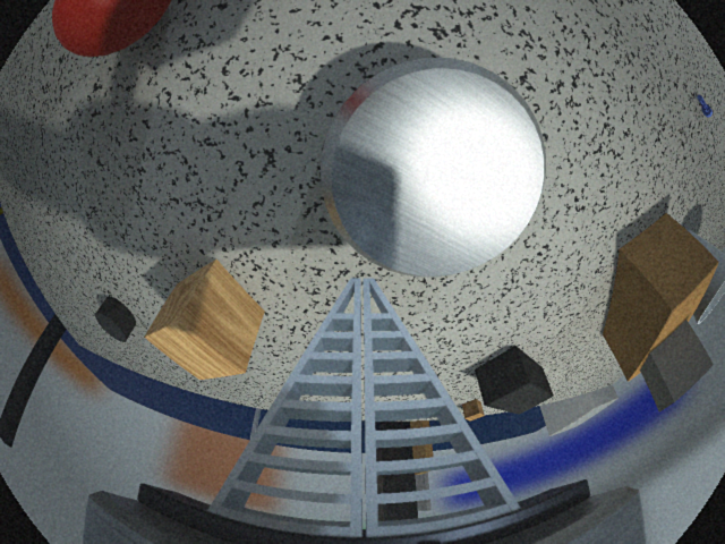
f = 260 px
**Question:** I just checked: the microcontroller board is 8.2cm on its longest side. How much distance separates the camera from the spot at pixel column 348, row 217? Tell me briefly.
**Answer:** The distance from the camera to the spot at pixel column 348, row 217 is 8.6cm.

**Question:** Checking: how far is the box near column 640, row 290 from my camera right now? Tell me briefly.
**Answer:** The camera sees the box near column 640, row 290 at a depth of 11.5cm.

